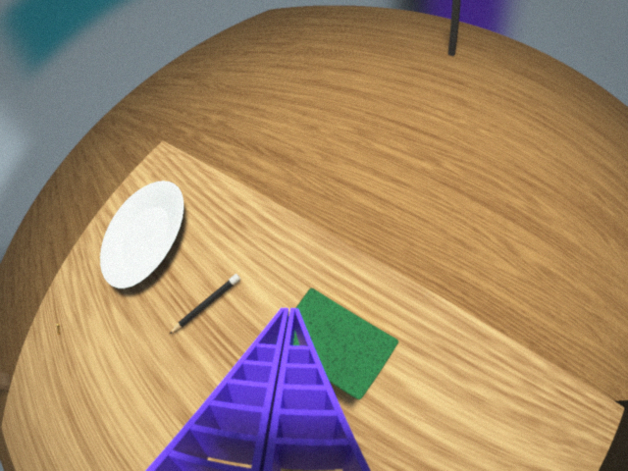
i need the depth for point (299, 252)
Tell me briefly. 27.1 cm, roughly.
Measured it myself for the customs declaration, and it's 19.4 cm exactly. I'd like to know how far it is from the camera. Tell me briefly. 19.4 cm, as you mentioned.
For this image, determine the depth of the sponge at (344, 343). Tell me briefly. The depth is 13 cm.
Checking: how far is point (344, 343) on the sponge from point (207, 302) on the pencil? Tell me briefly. Straight line: 11.2 cm.
